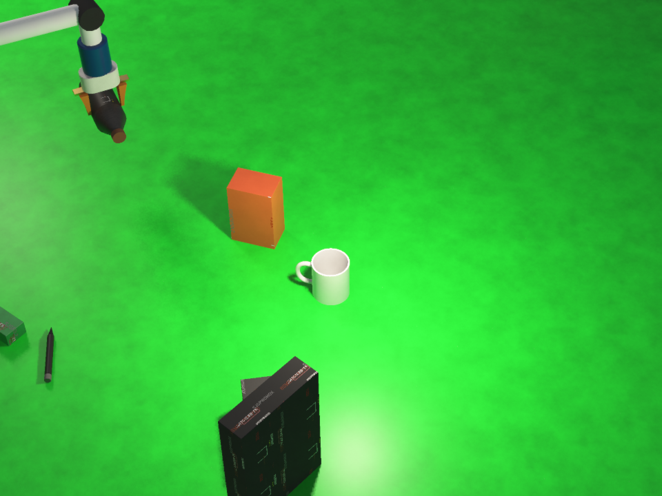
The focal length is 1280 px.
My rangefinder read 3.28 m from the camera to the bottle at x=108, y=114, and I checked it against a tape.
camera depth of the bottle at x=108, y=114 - 3.28 m.
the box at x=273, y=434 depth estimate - 2.63 m.
